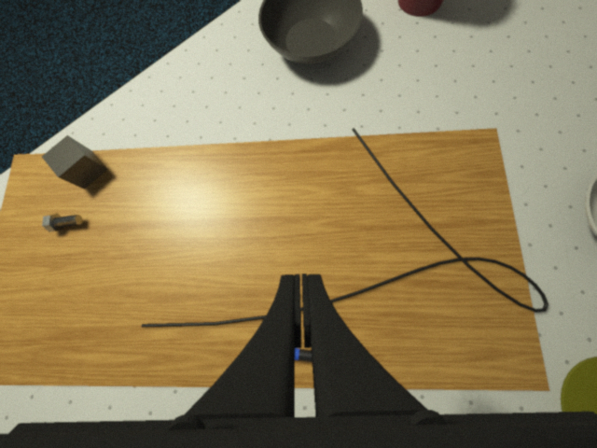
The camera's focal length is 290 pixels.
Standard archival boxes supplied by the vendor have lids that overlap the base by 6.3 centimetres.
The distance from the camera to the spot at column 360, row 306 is 29.2 centimetres.
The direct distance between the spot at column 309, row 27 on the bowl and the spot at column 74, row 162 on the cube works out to 32.5 centimetres.
